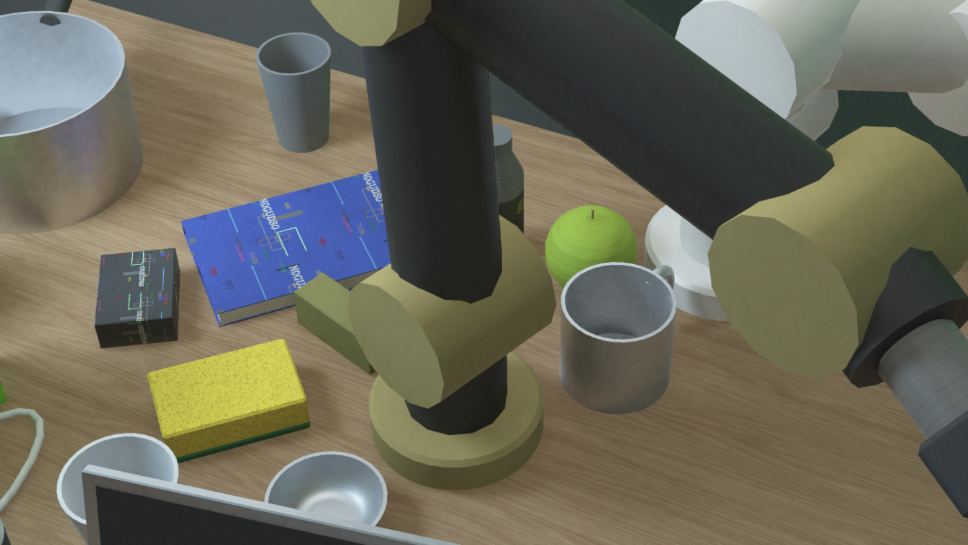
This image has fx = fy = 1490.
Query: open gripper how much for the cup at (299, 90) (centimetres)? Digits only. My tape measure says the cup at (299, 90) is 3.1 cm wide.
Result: 3.1
